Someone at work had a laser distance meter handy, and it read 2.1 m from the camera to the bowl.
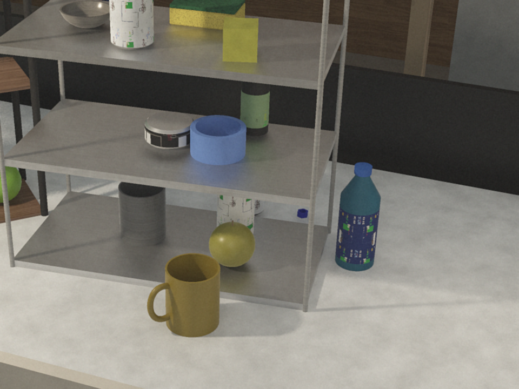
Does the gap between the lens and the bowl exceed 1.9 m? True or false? true
